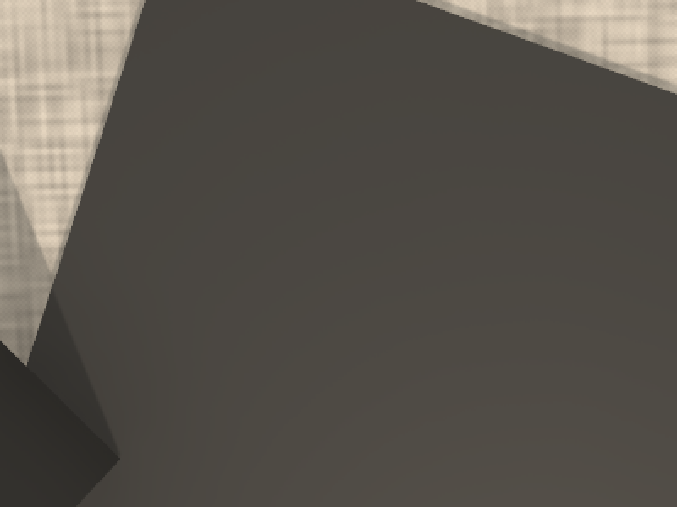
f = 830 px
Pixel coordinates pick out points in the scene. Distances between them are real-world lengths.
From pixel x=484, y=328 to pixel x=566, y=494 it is 49 mm.
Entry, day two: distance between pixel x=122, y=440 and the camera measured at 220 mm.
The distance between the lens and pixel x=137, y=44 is 210 mm.
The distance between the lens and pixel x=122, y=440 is 220 mm.
